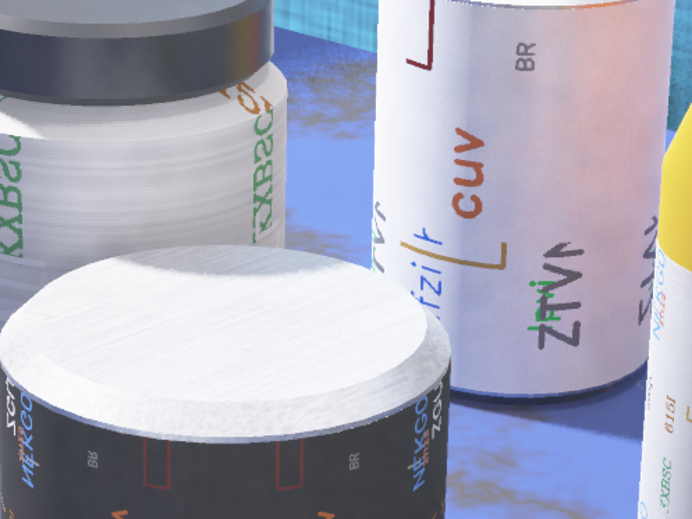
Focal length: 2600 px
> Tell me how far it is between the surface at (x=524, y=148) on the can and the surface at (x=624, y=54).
approx. 0.033 m
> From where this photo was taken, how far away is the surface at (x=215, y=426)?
approx. 0.392 m
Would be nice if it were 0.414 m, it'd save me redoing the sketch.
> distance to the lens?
approx. 0.392 m
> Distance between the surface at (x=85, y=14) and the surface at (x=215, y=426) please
approx. 0.094 m
